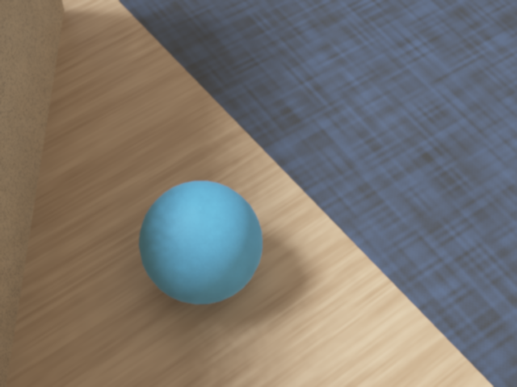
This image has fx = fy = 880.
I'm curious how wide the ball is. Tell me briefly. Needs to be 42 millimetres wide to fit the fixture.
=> The ball: about 55 millimetres.
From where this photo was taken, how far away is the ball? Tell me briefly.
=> 377 millimetres or so.
